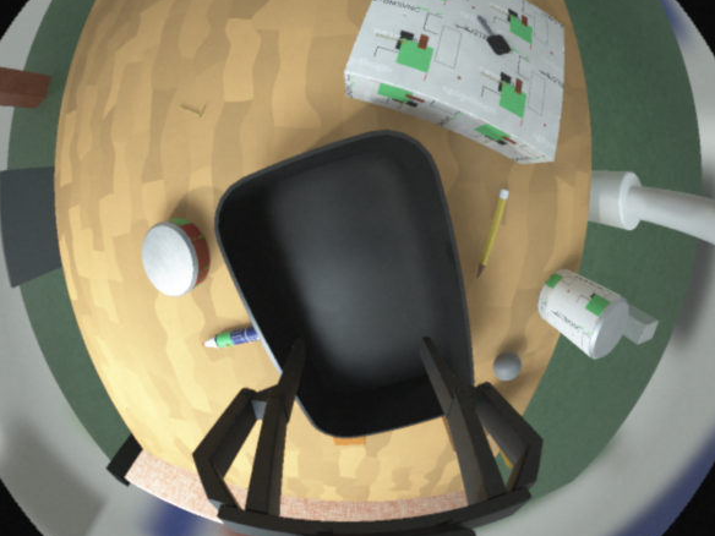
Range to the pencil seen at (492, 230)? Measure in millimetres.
245 mm
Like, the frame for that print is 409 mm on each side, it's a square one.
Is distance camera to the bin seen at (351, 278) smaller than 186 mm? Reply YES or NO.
NO
